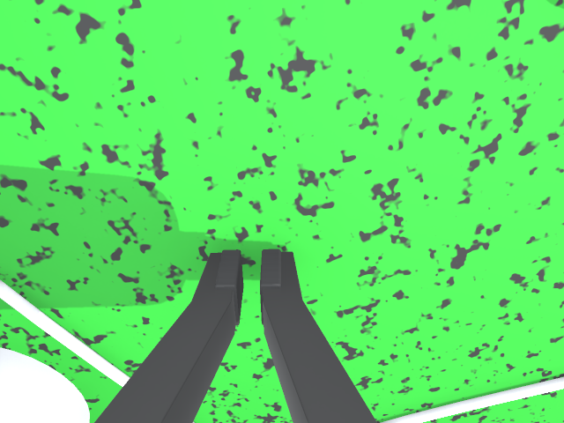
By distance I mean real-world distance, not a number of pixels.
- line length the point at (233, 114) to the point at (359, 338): 10.5 cm
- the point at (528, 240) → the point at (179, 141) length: 12.3 cm
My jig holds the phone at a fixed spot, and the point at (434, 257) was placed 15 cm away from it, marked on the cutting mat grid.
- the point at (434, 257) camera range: 15 cm
